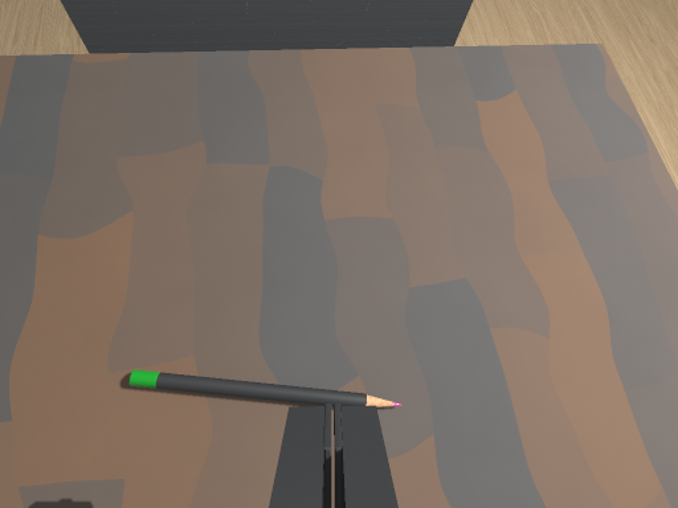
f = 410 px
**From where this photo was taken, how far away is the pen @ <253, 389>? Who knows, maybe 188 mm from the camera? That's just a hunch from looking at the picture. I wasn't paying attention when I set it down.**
219 mm

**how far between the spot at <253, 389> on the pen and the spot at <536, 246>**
204 mm

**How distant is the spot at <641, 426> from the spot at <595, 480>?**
45 mm

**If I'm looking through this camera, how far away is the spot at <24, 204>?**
254 mm

